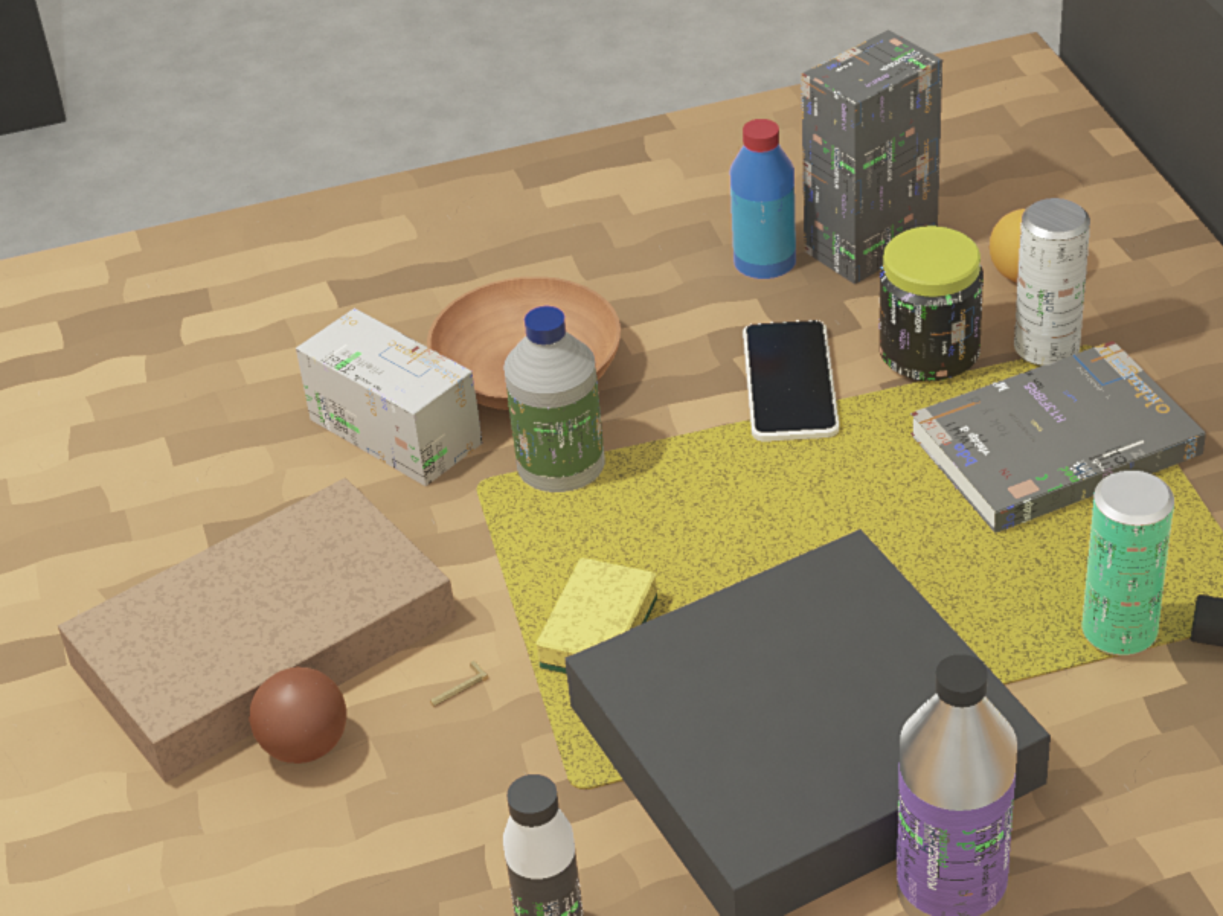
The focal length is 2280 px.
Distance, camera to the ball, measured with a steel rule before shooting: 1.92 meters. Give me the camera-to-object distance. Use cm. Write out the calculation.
Depth = 192.0 cm (your figure)
There's nothing to calculate: the depth is 192.0 cm.
